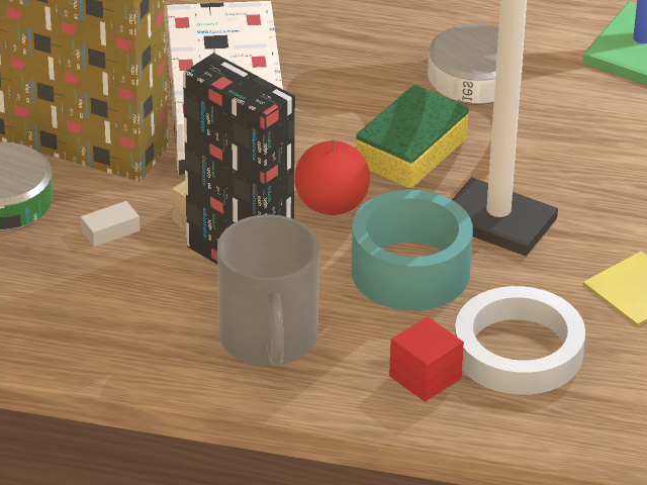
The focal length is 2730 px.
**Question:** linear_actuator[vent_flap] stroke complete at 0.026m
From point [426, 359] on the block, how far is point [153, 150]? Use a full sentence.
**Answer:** From point [426, 359] on the block to point [153, 150] it is 0.37m.

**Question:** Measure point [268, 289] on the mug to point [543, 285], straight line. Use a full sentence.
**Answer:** Measured point to point, point [268, 289] on the mug and point [543, 285] are 0.26m apart.

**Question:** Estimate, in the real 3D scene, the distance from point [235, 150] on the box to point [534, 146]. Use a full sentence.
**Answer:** The straight-line distance between point [235, 150] on the box and point [534, 146] is 0.34m.

